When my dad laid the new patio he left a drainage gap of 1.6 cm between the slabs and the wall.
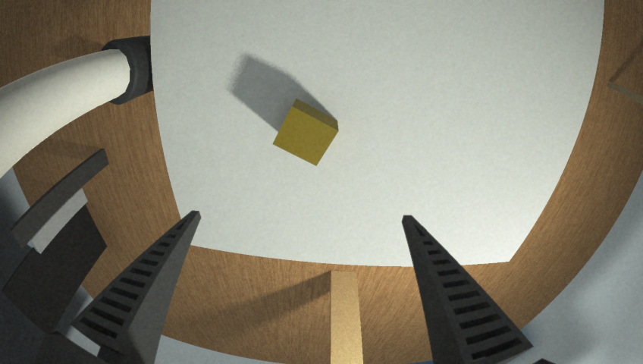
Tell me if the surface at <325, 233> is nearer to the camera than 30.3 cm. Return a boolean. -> false
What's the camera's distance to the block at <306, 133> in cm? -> 24.4 cm
